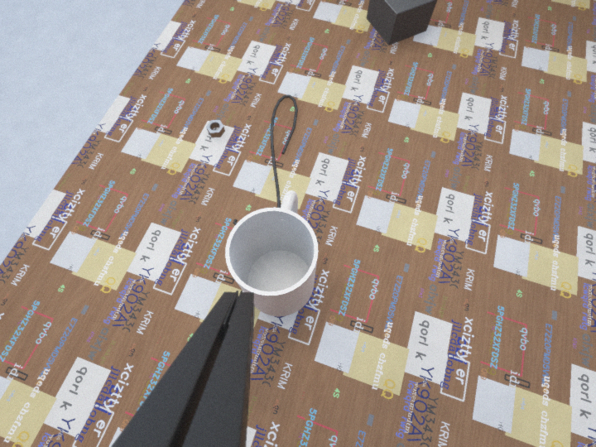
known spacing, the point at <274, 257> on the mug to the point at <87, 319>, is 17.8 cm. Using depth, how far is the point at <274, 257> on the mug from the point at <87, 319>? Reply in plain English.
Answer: 17.8 cm
